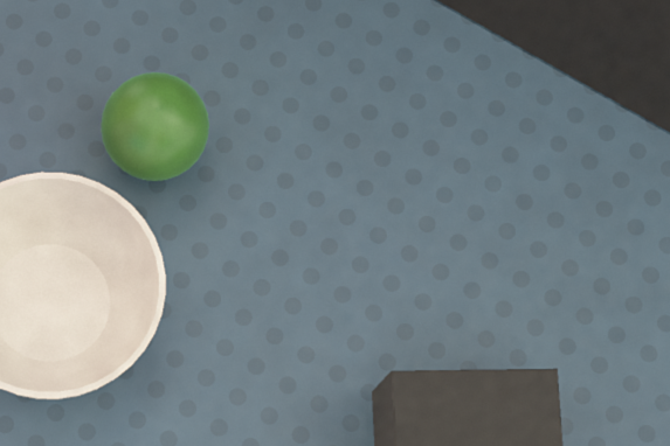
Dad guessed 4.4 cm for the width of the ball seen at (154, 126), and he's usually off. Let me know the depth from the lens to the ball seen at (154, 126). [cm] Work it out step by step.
Actual span ≈ 5.2 cm
Edges: (116, 164), (192, 89)
Span in the image = √((192 - 116)² + (164 - 89)²) = 107 px
Focal length ≈ 1870 px
Distance = focal length × actual span / span in the image = 1870 × 5.2 / 107 = 90.9 cm
